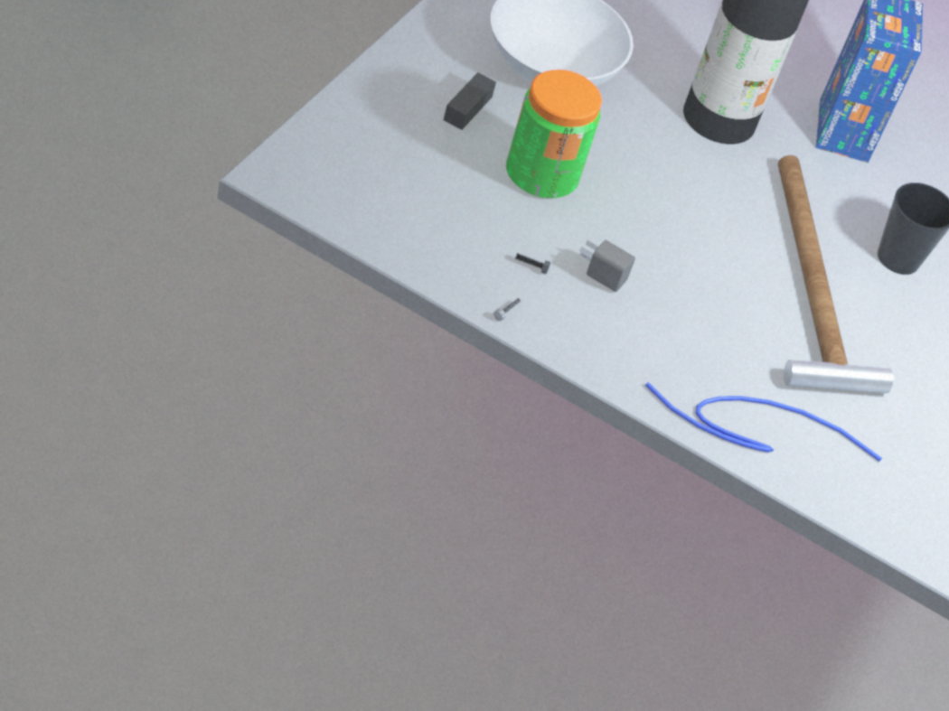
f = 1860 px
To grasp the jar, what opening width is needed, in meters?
around 0.08 metres
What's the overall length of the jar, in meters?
around 0.14 metres
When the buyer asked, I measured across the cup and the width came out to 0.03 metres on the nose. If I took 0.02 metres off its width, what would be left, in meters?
0.01 metres
